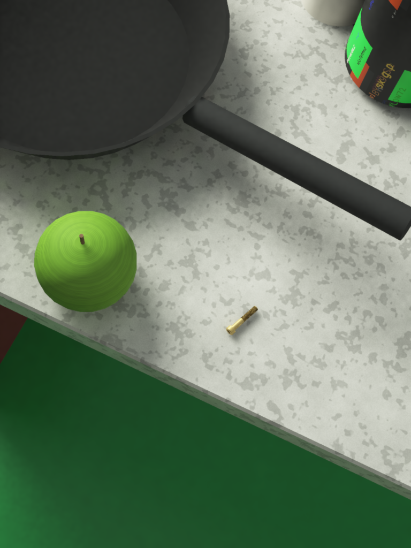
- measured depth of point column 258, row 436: 128.4cm
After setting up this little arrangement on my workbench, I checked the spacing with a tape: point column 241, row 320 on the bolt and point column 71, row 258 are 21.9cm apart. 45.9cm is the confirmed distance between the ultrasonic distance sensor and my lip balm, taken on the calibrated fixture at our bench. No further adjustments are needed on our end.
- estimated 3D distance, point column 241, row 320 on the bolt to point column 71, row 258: 21.9cm
